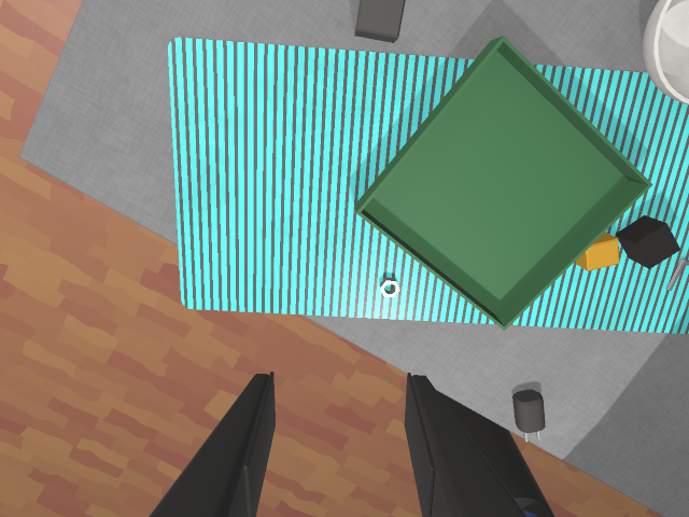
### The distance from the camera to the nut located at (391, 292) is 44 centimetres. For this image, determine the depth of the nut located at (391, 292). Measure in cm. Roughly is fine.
44 centimetres.

